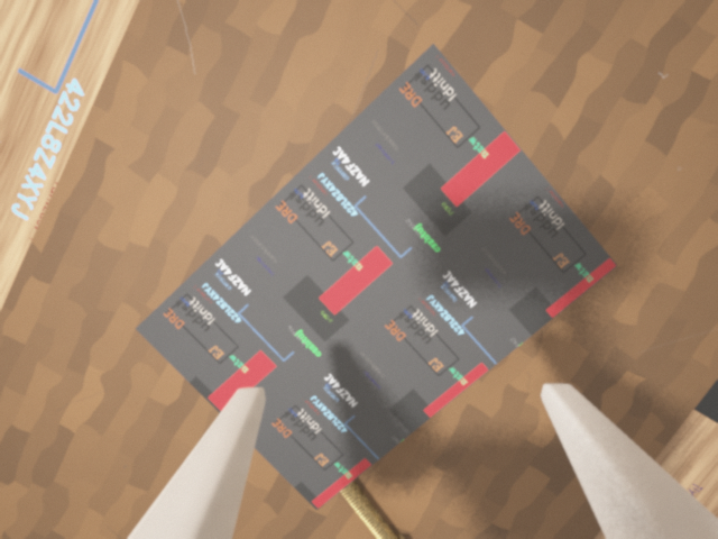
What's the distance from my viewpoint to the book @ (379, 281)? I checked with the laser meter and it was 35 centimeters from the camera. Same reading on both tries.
35 centimeters.
